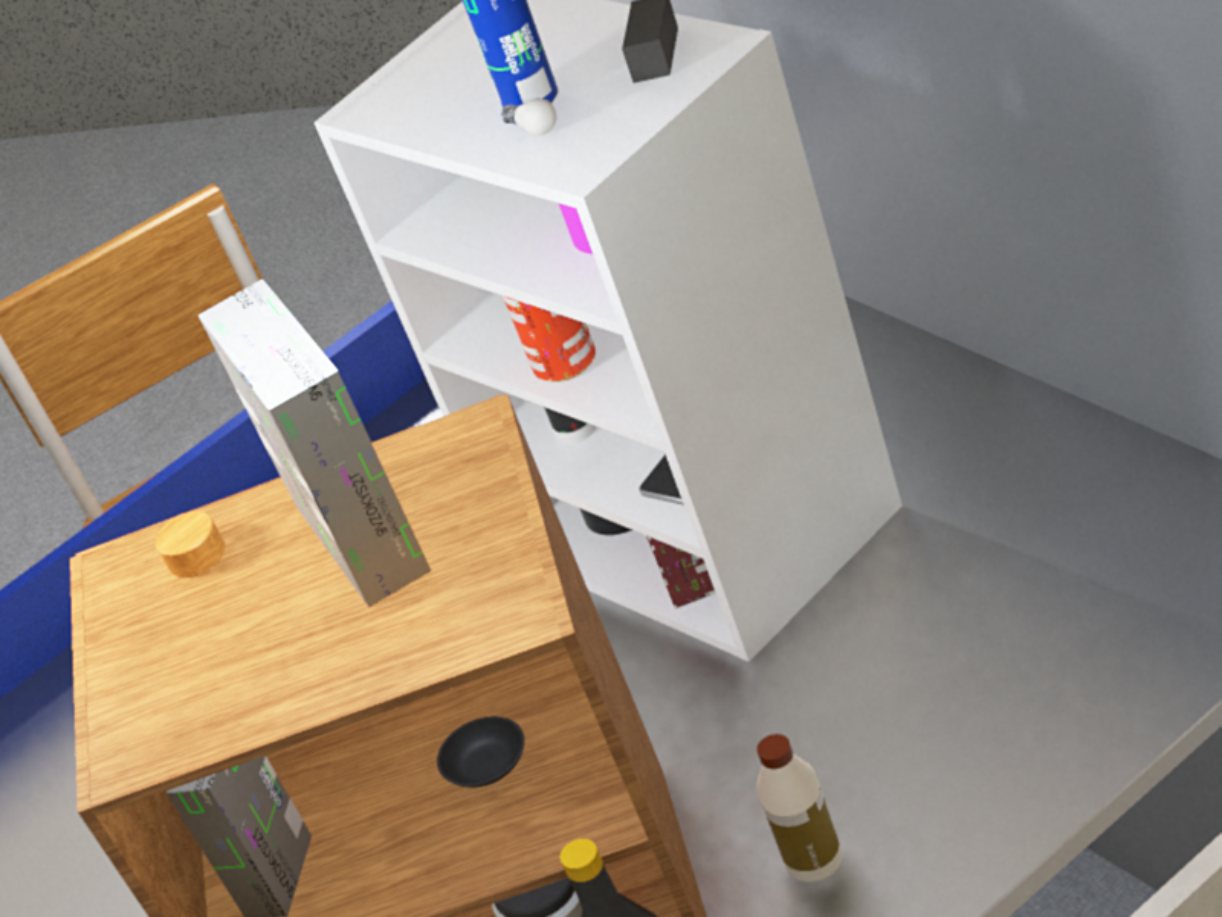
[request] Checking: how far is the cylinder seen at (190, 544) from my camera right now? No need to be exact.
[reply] That's 192 cm.
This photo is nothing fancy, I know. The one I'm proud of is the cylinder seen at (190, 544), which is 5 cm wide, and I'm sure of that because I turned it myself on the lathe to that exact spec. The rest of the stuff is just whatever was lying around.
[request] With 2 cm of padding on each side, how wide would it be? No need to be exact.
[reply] That comes to 9 cm.
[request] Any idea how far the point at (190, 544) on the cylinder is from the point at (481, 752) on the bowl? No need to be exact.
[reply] It comes to 31 cm.
